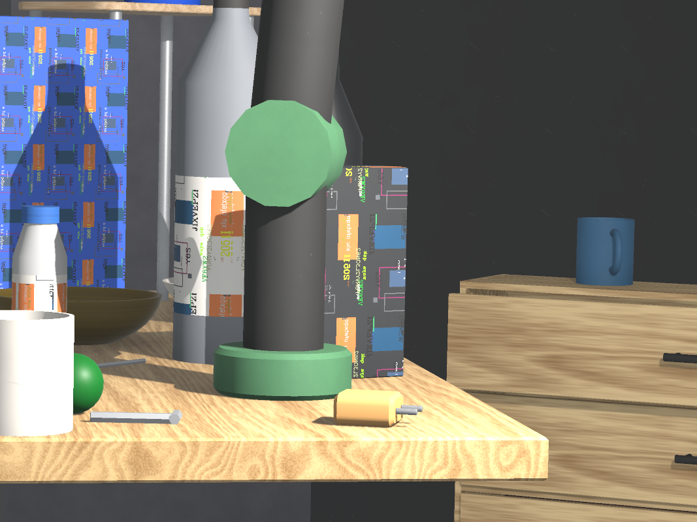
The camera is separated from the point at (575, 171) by 5.89 m.
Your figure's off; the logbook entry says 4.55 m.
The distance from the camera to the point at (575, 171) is 4.55 m.
